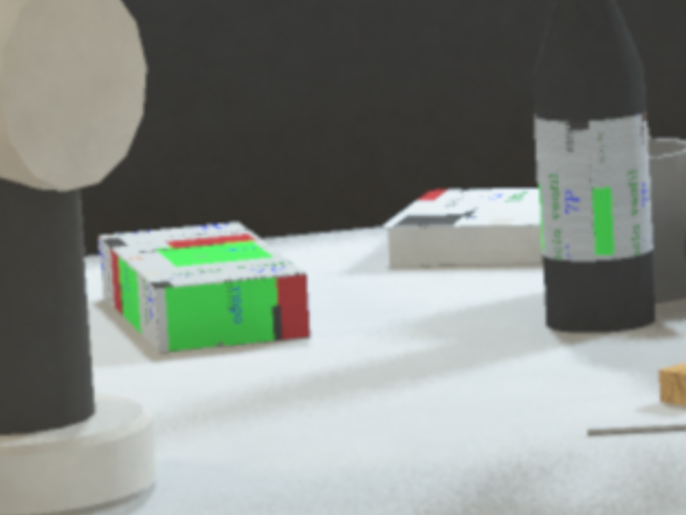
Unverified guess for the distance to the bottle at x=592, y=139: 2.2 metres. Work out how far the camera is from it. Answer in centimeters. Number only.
210
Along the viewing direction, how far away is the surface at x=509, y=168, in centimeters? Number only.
264
